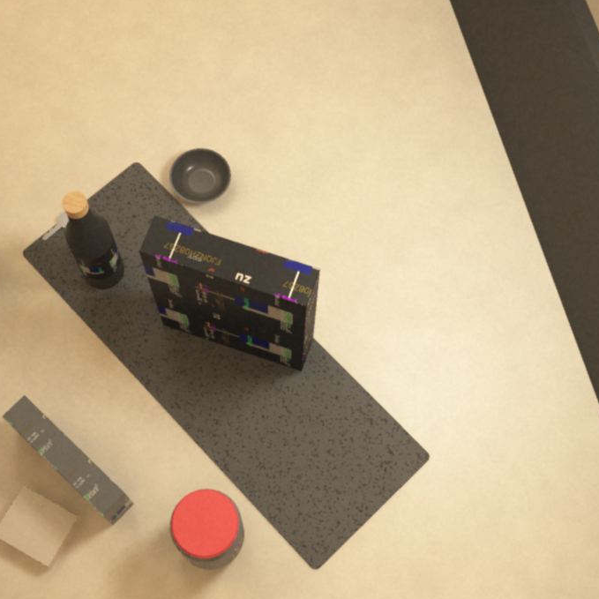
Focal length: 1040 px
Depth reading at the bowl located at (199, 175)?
5.1 feet.
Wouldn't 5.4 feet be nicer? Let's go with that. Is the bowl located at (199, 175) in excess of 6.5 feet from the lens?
No.
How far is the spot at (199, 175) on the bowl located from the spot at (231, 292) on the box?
1.2 feet.
